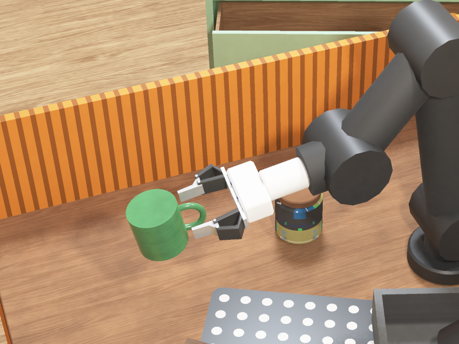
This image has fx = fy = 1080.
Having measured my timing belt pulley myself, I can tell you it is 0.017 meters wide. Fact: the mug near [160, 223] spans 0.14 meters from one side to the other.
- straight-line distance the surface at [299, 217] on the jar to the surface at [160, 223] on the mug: 0.52 meters
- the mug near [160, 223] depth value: 2.07 meters
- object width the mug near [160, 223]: 0.14 meters
